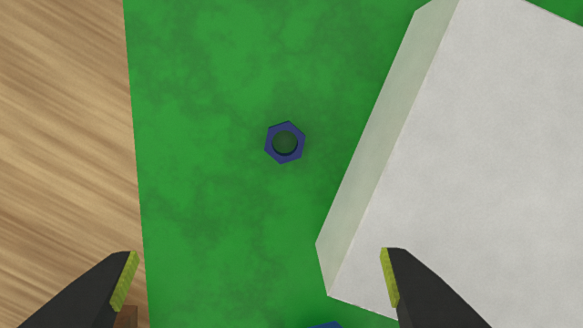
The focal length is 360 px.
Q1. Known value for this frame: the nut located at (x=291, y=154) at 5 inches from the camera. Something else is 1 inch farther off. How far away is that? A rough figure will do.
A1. 6 inches.

